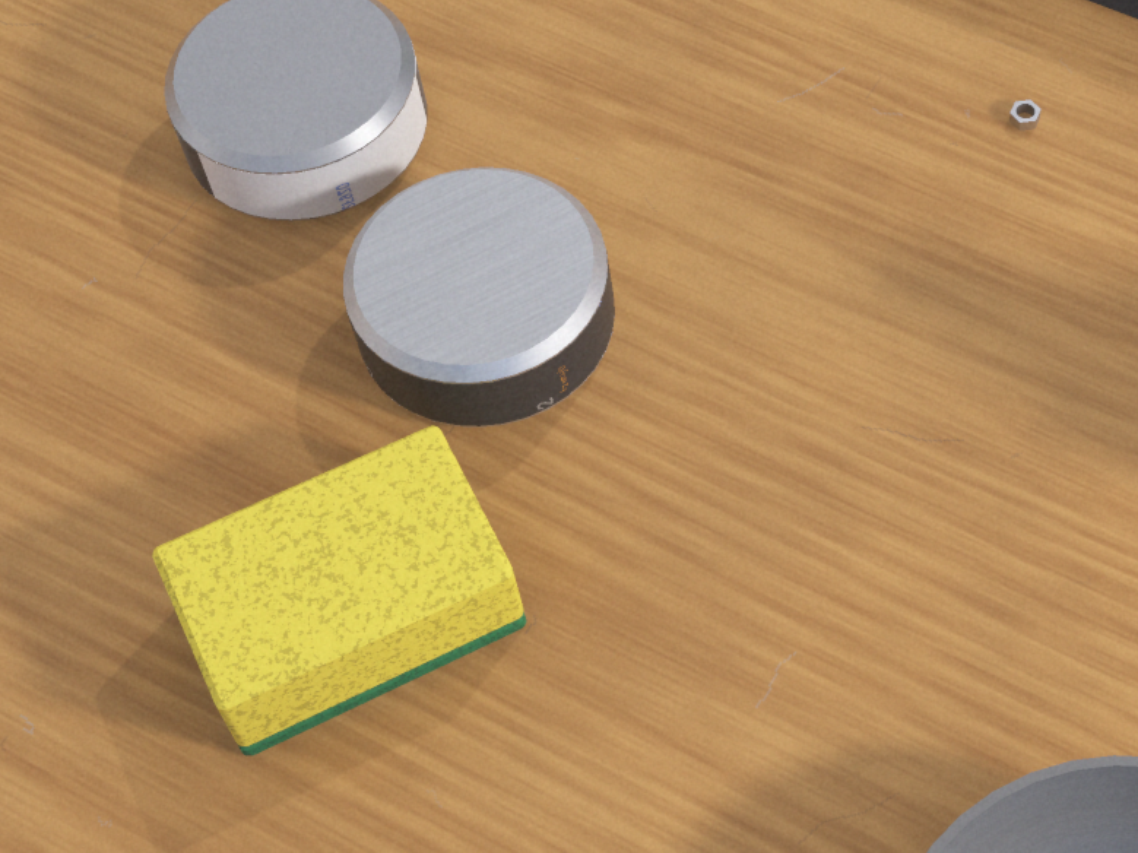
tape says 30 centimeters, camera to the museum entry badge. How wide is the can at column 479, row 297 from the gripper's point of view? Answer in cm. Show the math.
Depth ≈ 74.4 cm
Endpoints: (353, 329), (608, 265)
Apparent span = sqrt((608 - 353)^2 + (329 - 265)^2) = 263 px
Focal length ≈ 2330 px
Physical span = depth * apparent span / focal length = 74.4 * 263 / 2330 = 8.4 cm
